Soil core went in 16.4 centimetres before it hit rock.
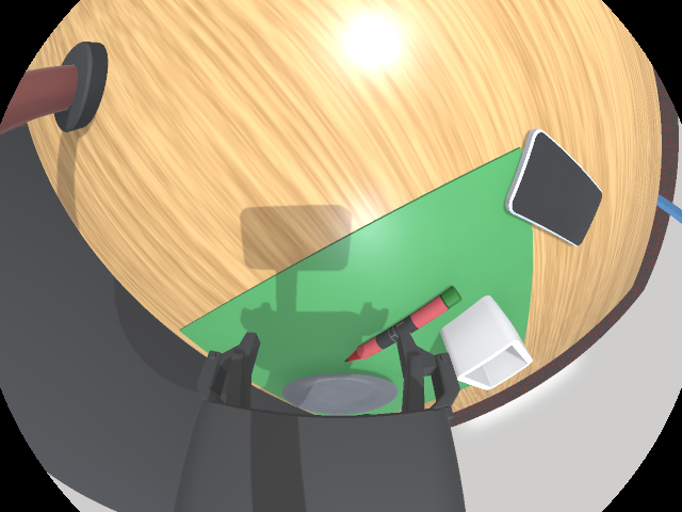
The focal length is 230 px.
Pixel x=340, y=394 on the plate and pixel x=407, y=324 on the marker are 19.1 centimetres apart.
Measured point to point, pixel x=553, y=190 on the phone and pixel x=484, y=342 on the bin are 15.2 centimetres apart.
